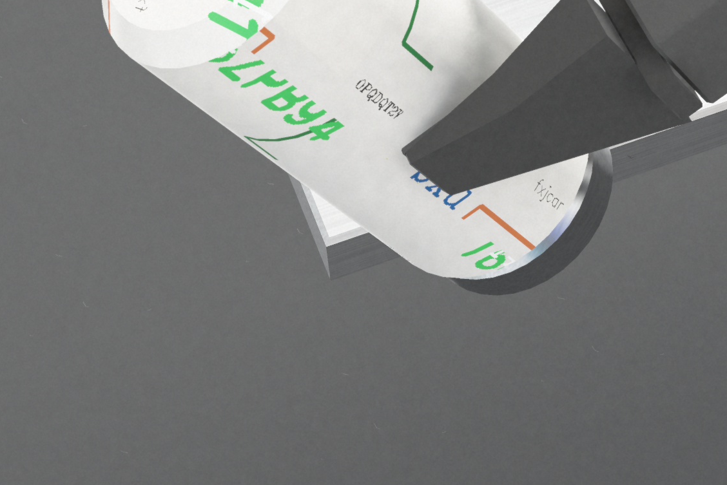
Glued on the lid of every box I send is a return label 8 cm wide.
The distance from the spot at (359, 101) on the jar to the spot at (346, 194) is 4 cm.
